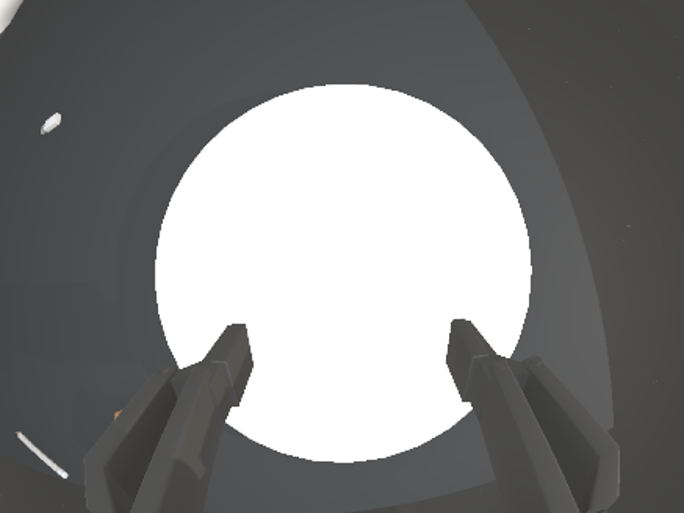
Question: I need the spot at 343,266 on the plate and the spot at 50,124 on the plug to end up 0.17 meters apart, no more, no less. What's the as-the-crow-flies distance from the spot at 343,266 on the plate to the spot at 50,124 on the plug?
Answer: 0.4 meters

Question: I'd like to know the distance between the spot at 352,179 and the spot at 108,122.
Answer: 0.26 meters

